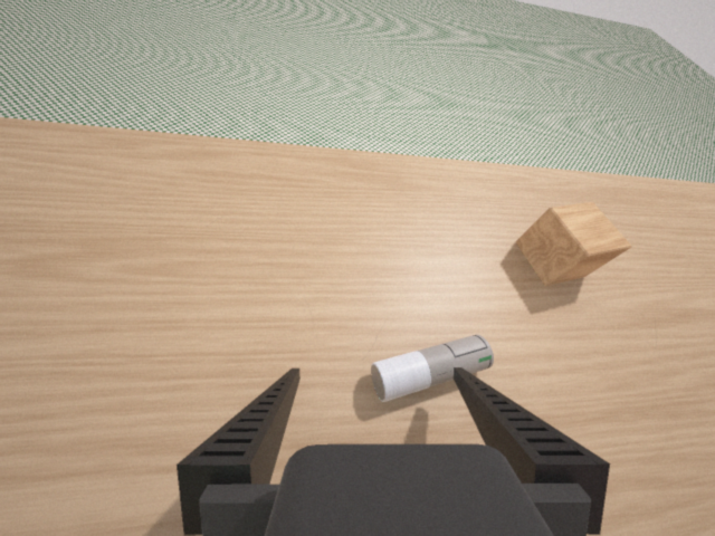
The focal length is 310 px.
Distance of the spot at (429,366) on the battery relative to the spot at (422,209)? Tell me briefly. About 14.2 cm apart.
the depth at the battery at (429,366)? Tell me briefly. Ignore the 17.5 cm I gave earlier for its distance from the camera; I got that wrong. Somewhere near 16.8 cm.
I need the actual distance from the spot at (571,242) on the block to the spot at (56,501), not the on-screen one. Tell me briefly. ~31.1 cm
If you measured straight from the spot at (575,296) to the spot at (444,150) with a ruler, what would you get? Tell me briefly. About 178.2 cm, straight-line.
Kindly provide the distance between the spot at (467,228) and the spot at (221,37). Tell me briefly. About 258.6 cm.
